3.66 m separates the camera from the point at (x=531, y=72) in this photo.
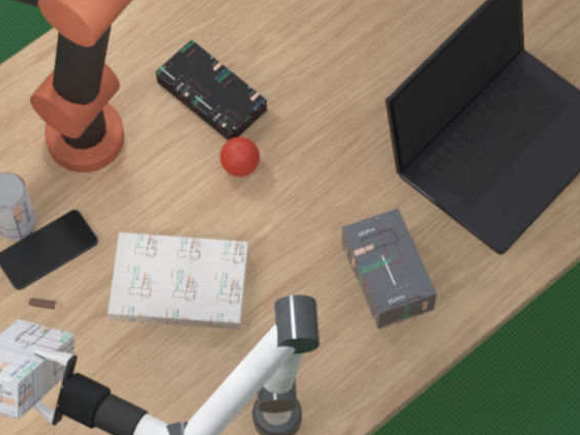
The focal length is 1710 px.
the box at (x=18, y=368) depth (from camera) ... 2.97 m
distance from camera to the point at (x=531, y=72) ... 3.66 m
